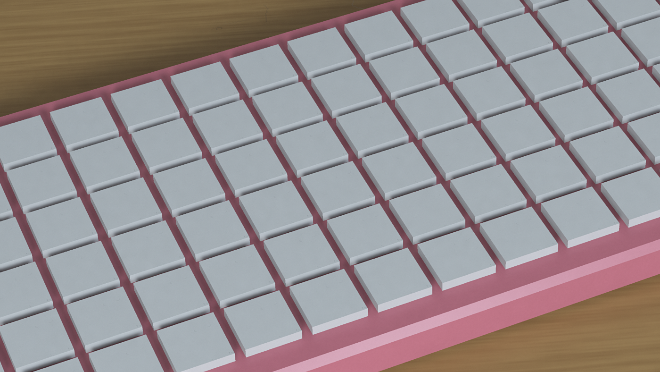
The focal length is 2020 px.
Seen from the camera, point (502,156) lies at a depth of 58.2 centimetres.
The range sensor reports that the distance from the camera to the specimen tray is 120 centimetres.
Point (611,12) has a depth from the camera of 62.3 centimetres.
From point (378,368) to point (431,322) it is 1.9 centimetres.
